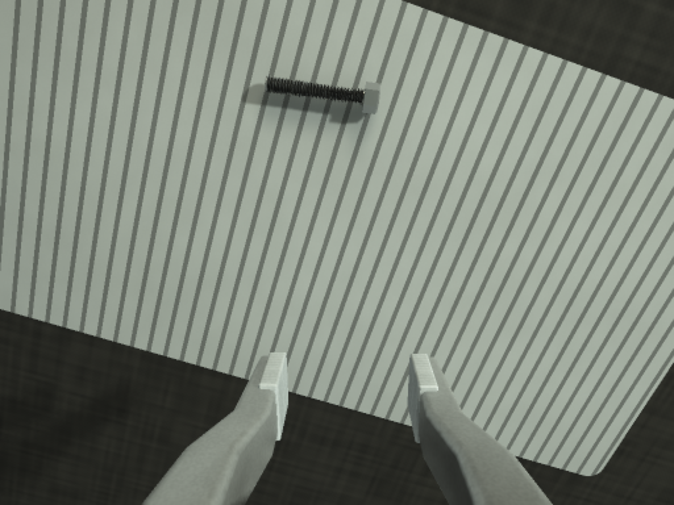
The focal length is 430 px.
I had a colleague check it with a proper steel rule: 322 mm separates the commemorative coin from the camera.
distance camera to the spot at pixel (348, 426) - 280 mm.
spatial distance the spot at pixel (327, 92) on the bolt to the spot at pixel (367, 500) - 269 mm.
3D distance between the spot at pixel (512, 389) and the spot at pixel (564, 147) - 148 mm.
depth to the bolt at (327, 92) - 206 mm.
